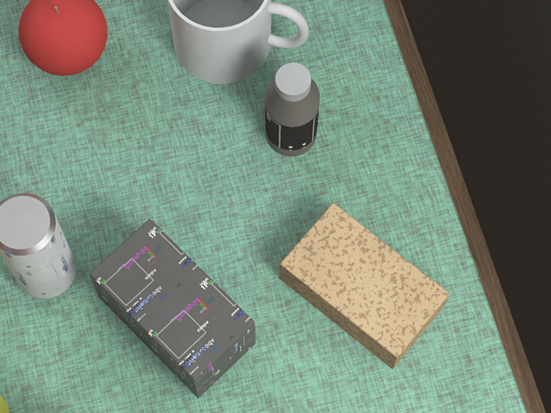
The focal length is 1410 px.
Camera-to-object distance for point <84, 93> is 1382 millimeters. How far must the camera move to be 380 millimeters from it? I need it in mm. It works out to 1002 millimeters.
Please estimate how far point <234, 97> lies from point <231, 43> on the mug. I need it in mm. 88 millimeters
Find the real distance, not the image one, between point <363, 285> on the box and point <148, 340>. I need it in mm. I get 198 millimeters.
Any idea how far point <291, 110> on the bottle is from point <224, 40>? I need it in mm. Straight line: 94 millimeters.
